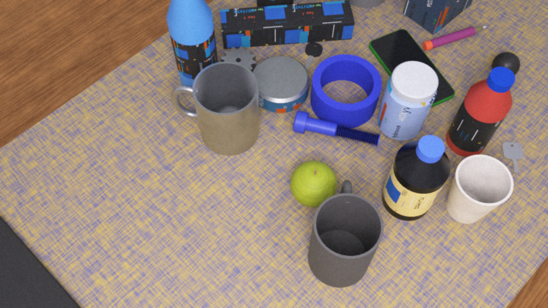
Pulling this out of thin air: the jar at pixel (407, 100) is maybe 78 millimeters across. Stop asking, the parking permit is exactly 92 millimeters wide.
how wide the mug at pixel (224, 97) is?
100 millimeters.
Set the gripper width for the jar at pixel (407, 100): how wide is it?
62 millimeters.
